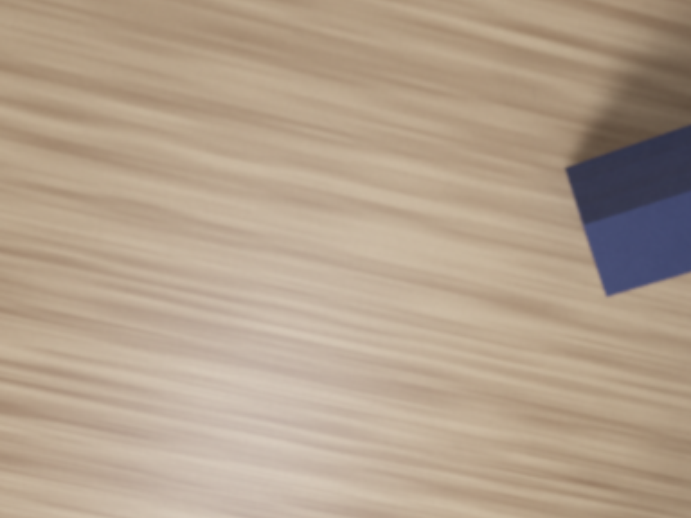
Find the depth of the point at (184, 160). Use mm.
257 mm from the camera.

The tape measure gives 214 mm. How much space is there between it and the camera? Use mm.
214 mm, going by the figure you gave.

